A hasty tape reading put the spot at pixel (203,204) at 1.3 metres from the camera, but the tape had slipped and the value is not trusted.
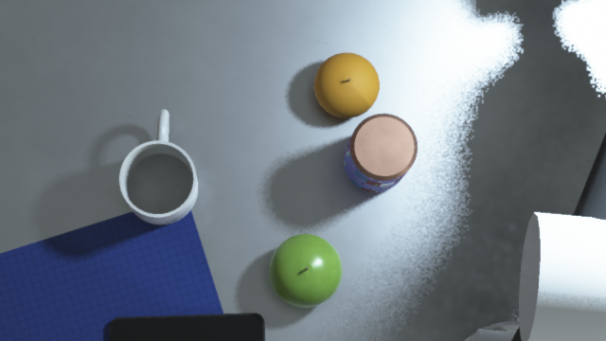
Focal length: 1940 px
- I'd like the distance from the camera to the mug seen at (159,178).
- Roughly 1.99 metres from the viewpoint.
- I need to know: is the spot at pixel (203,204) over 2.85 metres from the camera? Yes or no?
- No
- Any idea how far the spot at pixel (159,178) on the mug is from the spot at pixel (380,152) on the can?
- 0.25 metres or so.
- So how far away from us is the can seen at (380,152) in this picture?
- Estimated at 1.88 metres.
